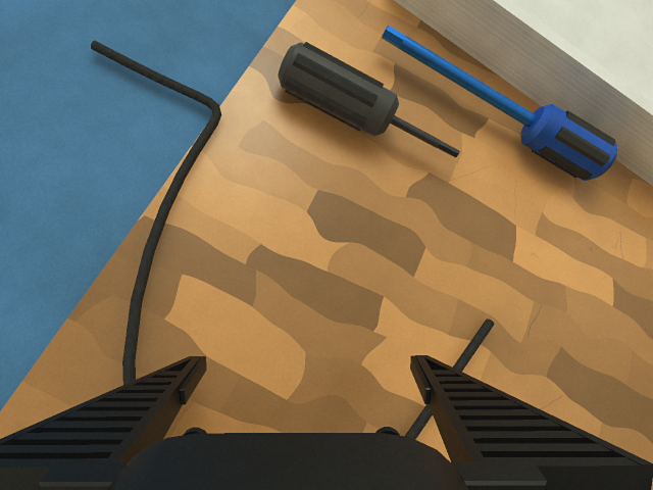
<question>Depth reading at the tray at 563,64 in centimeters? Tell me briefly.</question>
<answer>The scene depth at the tray at 563,64 is 20.9 centimeters.</answer>
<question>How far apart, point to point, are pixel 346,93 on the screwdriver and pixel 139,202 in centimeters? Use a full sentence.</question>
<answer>As the crow flies, pixel 346,93 on the screwdriver to pixel 139,202 is 9.6 centimeters.</answer>
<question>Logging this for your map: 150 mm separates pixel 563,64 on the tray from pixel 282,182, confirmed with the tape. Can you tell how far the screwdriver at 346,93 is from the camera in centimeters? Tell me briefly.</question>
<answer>The scene depth at the screwdriver at 346,93 is 18.2 centimeters.</answer>
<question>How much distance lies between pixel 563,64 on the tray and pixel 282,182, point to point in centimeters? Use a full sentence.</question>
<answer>The Euclidean distance from pixel 563,64 on the tray to pixel 282,182 measures 15 centimeters.</answer>
